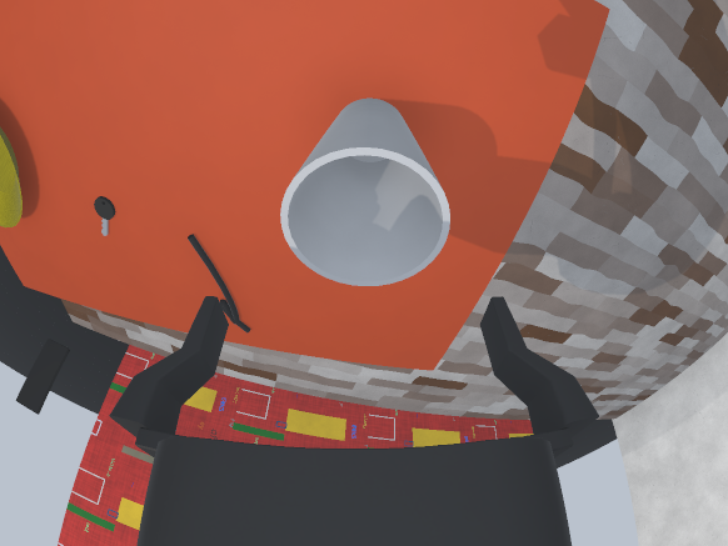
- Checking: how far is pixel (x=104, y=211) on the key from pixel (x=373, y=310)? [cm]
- 27.8 centimetres.
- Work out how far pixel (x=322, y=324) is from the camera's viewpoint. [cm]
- 34.7 centimetres.
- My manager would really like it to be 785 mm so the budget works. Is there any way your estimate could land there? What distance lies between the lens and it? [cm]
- 34.7 centimetres.
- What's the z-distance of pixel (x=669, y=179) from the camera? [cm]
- 20.4 centimetres.
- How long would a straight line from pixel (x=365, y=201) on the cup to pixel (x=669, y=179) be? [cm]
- 27.1 centimetres.
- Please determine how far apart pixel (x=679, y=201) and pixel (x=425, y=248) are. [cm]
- 28.7 centimetres.
